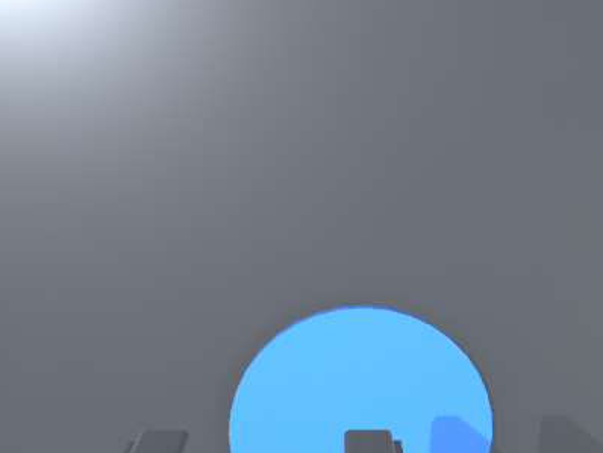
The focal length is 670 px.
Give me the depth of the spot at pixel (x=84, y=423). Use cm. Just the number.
24.5
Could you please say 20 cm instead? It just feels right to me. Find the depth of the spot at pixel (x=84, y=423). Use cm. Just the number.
24.5
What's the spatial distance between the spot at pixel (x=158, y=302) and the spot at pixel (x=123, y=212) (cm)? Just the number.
3.3
